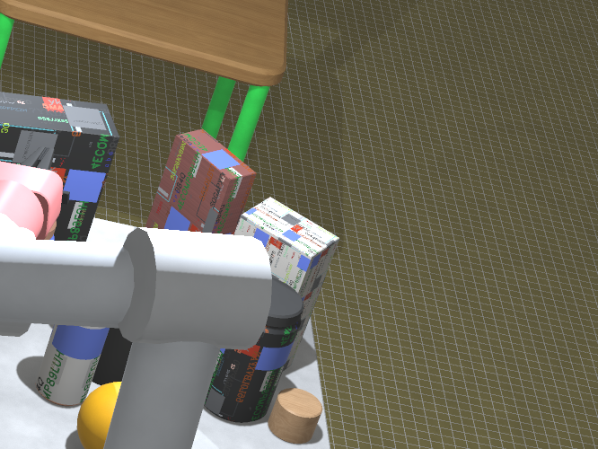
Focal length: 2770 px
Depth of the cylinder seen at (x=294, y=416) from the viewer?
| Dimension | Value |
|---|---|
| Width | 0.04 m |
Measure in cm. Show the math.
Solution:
Real size = 4.0 cm (as stated)
Opposite edges: (273, 407), (316, 424)
Size in pixels = sqrt((316 - 273)^2 + (424 - 407)^2) = 46 px
Depth = focal length * real size / size in pixels = 2770 * 4.0 / 46 = 240.9 cm
